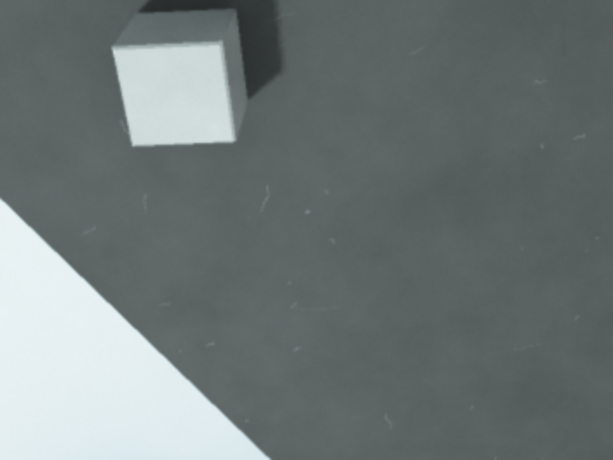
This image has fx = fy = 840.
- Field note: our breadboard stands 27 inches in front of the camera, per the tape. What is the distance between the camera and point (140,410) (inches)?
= 53.6
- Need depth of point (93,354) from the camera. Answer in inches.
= 51.3
